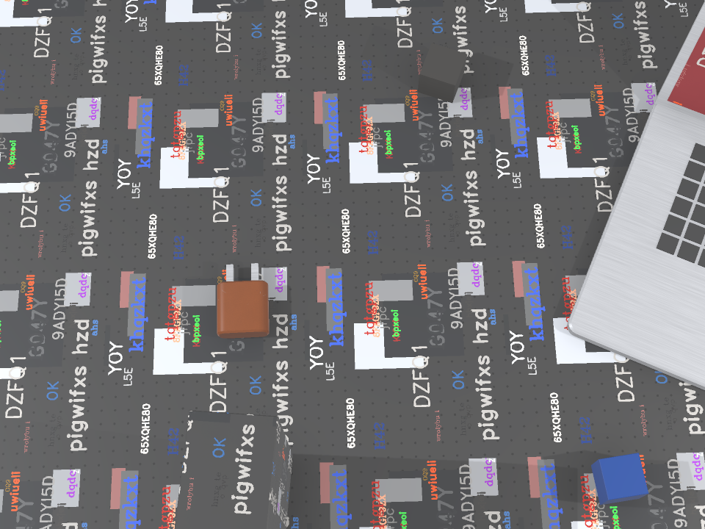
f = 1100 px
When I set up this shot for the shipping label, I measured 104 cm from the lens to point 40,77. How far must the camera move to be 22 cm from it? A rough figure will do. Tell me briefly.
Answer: It works out to 82 cm.
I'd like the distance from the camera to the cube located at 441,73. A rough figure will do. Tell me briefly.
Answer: The depth of the cube located at 441,73 is 100 cm.
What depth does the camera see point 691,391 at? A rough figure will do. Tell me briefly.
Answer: Point 691,391 sits 94 cm from the camera.
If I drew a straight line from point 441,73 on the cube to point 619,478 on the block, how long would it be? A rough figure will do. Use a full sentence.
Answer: The straight-line distance between point 441,73 on the cube and point 619,478 on the block is 39 cm.
